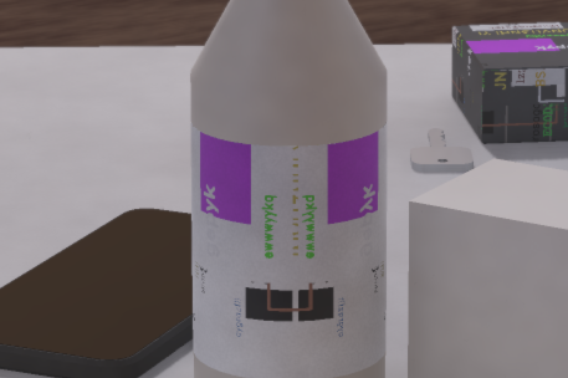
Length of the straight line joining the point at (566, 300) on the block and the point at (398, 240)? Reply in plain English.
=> approx 19.2 cm
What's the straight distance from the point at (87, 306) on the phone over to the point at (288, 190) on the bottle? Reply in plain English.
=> I get 12.6 cm.
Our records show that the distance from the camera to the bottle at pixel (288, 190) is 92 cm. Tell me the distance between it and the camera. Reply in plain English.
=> 92 cm, as you mentioned.
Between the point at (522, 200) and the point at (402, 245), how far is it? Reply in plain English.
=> 16.4 cm
